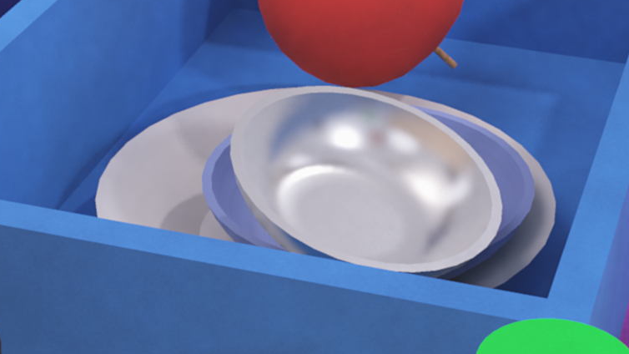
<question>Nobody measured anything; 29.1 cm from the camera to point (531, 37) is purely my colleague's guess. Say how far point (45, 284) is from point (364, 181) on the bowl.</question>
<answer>11.7 cm</answer>
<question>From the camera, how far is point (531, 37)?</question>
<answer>65.5 cm</answer>
